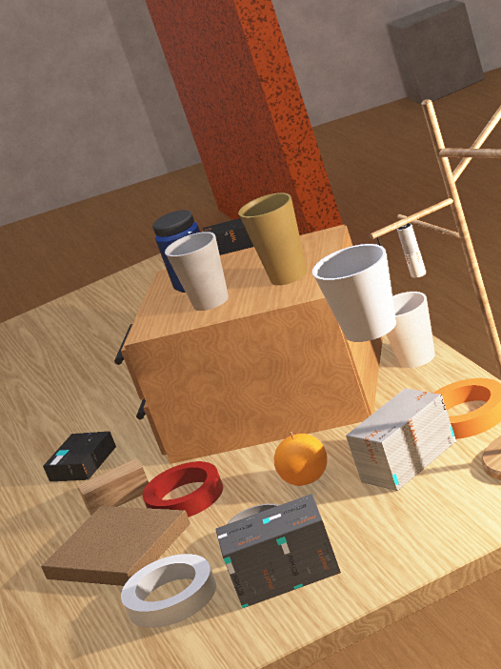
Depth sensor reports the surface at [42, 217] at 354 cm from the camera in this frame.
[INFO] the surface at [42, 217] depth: 354 cm
